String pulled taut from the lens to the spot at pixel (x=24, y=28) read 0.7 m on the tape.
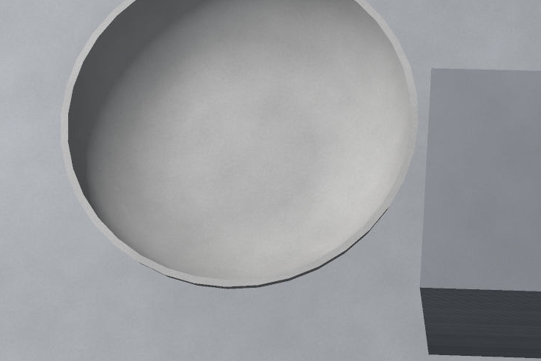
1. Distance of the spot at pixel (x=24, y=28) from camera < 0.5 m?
No
